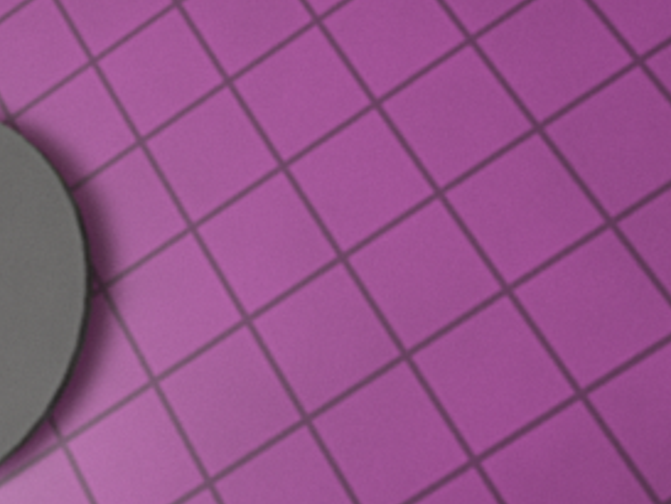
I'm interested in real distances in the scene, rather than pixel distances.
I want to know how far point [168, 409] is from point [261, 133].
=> approximately 5.9 cm
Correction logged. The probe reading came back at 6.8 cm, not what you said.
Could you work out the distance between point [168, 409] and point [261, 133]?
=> 6.8 cm
